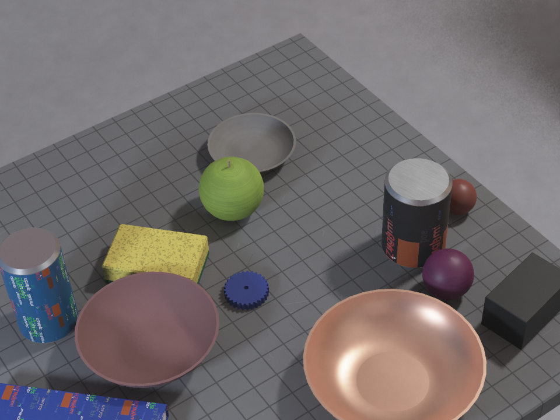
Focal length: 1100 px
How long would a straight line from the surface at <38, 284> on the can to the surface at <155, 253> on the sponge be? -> around 16 centimeters
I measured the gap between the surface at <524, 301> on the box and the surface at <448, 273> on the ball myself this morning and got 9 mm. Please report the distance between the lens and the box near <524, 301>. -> around 116 centimeters
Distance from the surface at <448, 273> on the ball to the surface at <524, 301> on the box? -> About 9 centimeters, going by the photo. Is 9 mm a typo?
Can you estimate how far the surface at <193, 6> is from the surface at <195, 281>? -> around 179 centimeters
